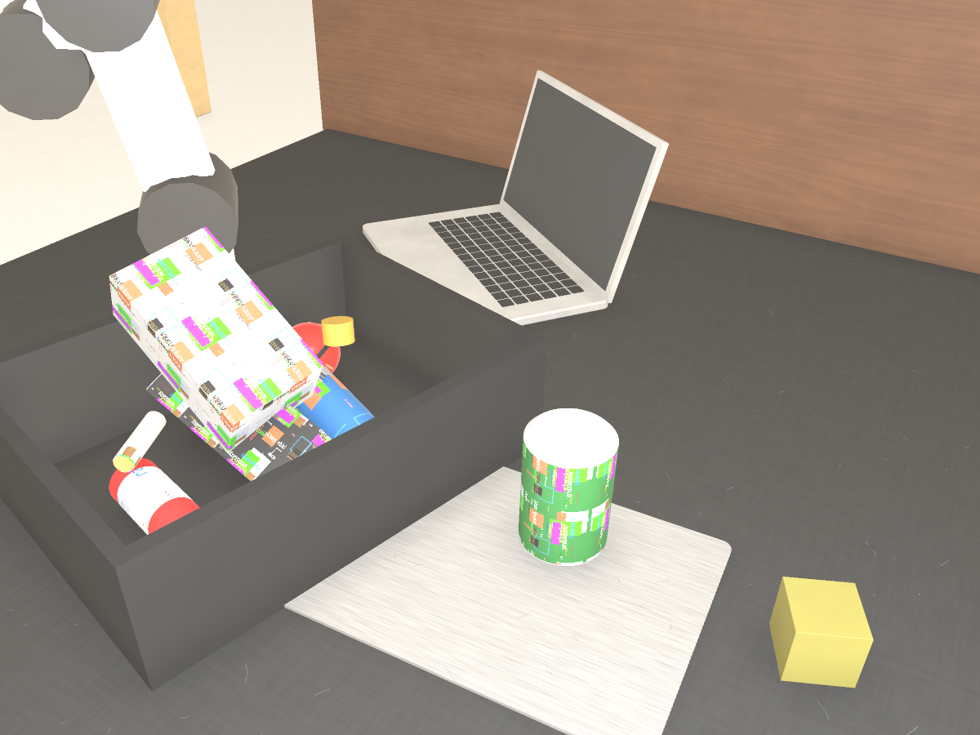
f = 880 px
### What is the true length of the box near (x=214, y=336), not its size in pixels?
16.2 cm

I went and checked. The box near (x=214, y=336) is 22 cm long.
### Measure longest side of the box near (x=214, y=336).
22 cm

